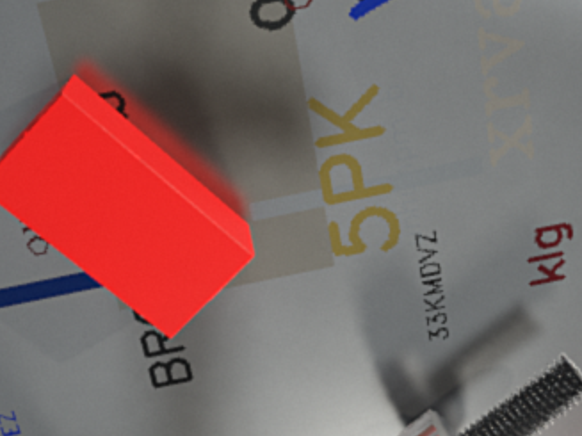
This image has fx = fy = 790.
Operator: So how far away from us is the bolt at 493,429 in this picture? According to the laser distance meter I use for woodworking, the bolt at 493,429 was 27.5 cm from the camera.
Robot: 27.5 cm
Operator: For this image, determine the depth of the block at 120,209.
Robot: around 22.6 cm
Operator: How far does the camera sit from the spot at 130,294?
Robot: around 23.7 cm
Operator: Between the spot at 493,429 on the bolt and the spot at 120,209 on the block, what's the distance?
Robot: around 14.6 cm
